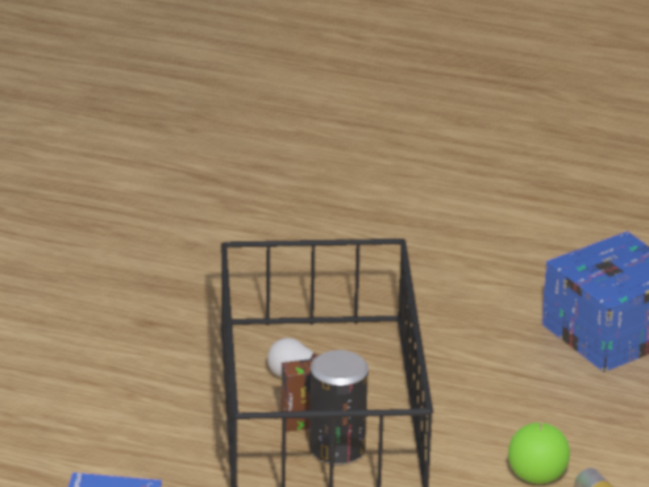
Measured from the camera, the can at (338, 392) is 11.4 ft away.
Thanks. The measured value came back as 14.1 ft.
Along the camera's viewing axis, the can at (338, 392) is 14.1 ft out.
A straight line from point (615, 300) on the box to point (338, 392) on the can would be 1.6 ft long.
